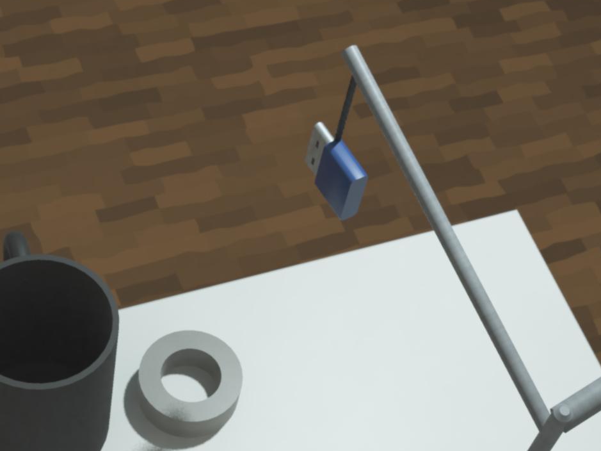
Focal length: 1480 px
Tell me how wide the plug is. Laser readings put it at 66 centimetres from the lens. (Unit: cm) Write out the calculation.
Depth ≈ 66.0 cm (as stated)
Edge pixels: (311, 137), (358, 204)
Span in pixels = √((358 − 311)² + (204 − 137)²) = 82 px
Physical span = depth × span in pixels ÷ focal length = 66.0 × 82 ÷ 1480 = 3.7 cm
